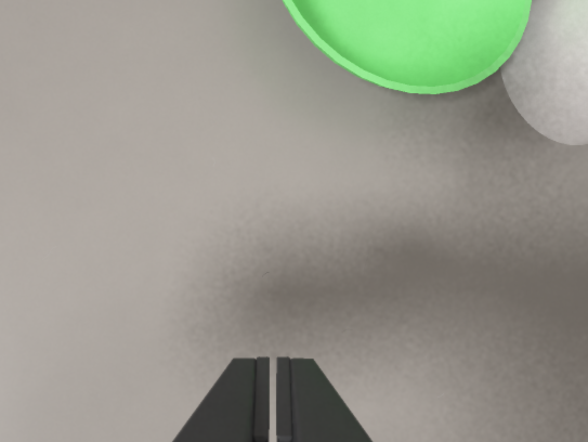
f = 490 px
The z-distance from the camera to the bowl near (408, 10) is 8.7 in.
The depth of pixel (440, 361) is 8.2 in.
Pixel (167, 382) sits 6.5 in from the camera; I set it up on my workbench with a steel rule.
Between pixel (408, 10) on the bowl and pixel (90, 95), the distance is 5.4 in.
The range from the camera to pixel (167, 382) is 6.5 in.
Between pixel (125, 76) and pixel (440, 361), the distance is 6.4 in.
